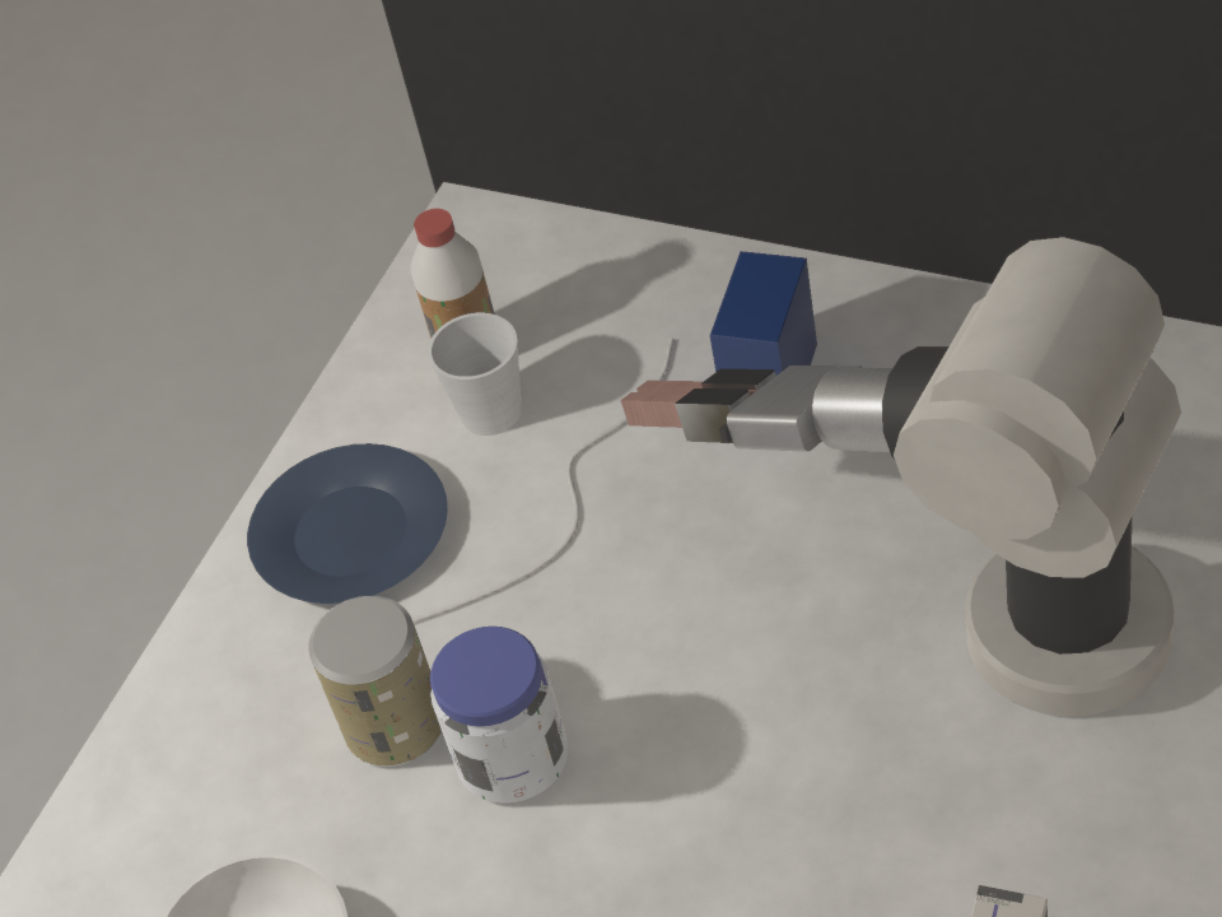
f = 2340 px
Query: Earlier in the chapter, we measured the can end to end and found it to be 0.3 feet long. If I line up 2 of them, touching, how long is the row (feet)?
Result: 0.6 feet
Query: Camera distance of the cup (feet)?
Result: approximately 4.5 feet
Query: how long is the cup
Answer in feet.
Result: approximately 0.2 feet
